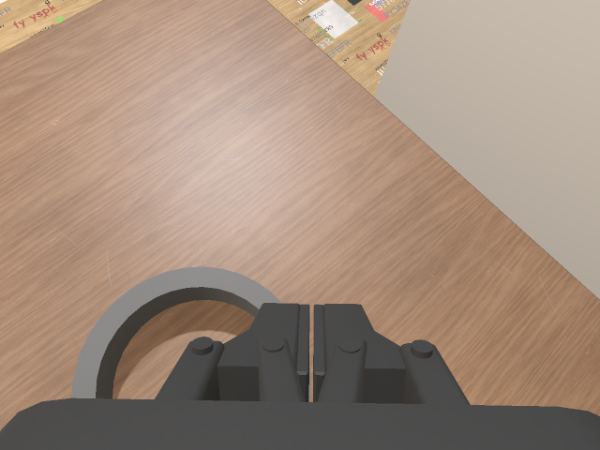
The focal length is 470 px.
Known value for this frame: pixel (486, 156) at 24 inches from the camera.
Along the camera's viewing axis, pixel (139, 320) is 7 inches out.
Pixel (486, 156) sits 24 inches from the camera.
